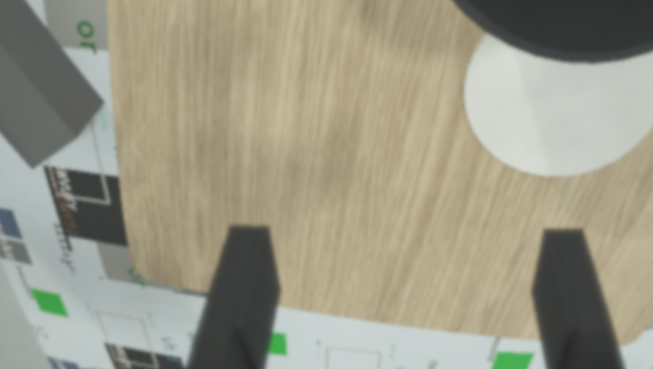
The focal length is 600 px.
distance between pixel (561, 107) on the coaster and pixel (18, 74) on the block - 9.6 inches.
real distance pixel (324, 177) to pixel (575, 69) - 5.1 inches.
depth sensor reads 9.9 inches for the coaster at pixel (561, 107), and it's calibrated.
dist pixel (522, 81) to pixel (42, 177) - 10.5 inches.
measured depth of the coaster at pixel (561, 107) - 9.9 inches.
